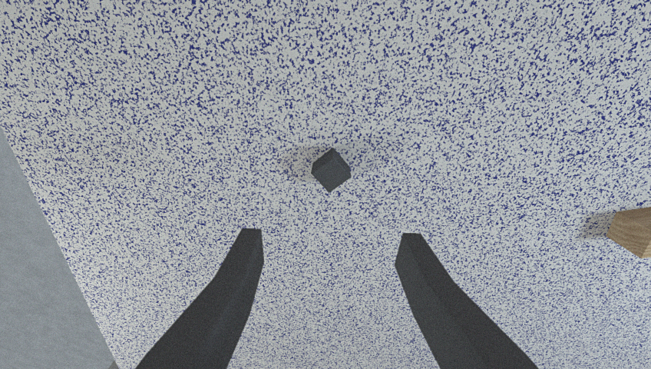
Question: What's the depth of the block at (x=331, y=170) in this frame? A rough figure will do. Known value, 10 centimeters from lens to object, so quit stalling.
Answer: 10 centimeters

